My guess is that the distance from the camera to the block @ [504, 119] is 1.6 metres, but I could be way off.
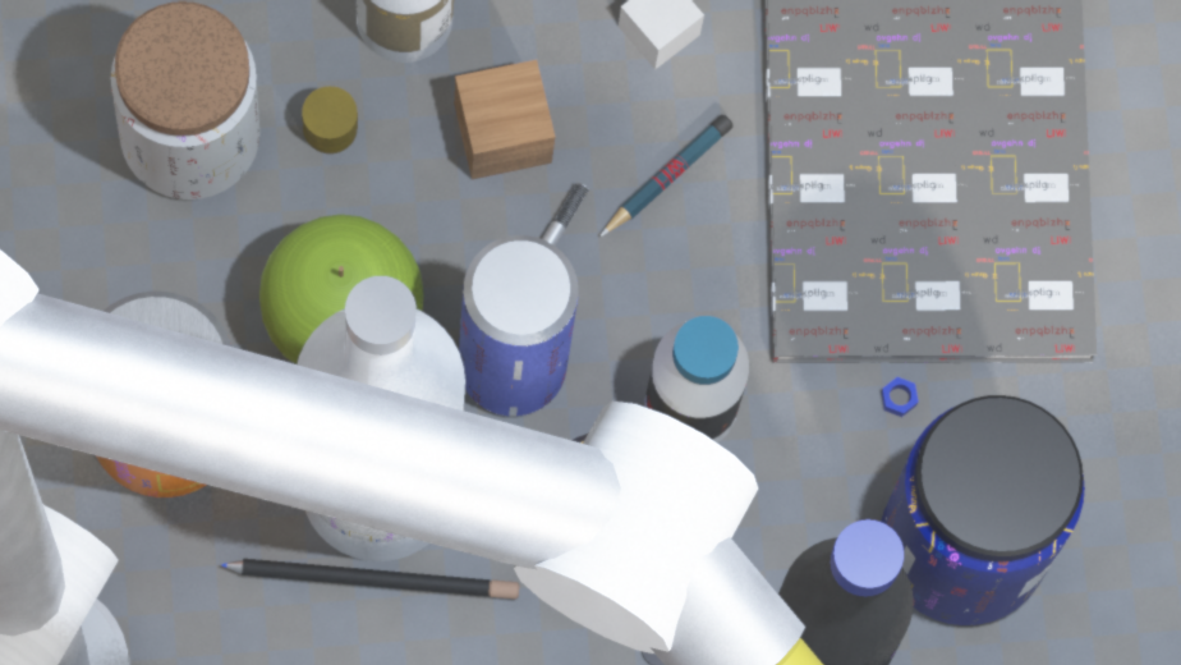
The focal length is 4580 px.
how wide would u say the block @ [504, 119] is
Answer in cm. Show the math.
Depth: about 222.6 cm
Edges: (460, 128), (549, 110)
Apparent size = sqrt((549 - 460)^2 + (128 - 110)^2) = 91 px
Real size = depth * apparent size / focal length = 222.6 * 91 / 4580 = 4.4 cm
